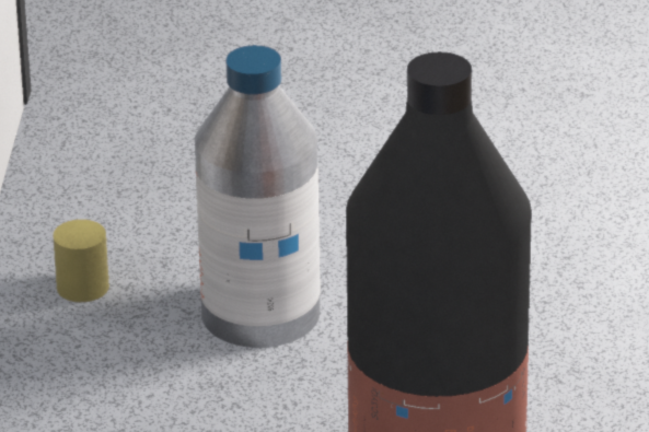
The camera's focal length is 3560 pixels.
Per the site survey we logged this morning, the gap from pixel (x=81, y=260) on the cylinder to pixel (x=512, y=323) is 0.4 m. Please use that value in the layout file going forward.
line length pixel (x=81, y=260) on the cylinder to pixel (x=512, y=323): 0.4 m
